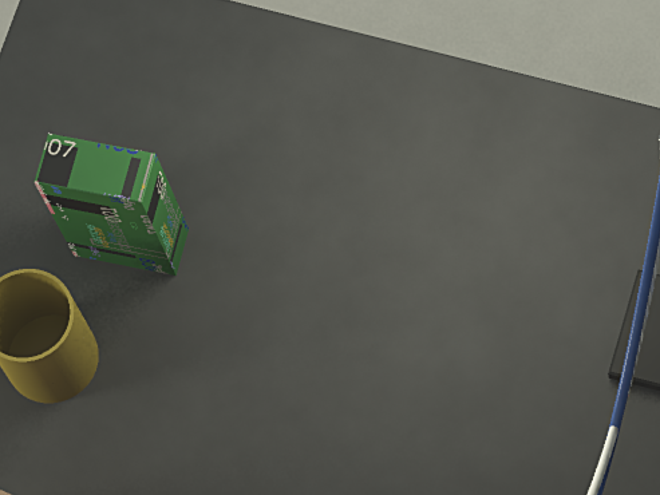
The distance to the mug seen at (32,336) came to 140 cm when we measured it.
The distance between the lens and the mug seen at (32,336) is 140 cm.
